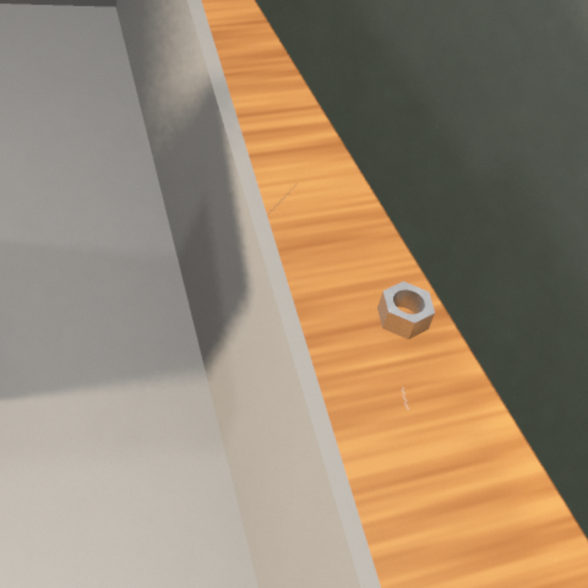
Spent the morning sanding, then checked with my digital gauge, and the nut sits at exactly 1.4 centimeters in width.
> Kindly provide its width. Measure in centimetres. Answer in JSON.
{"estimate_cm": 1.4}
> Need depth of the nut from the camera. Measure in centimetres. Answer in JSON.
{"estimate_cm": 38.4}
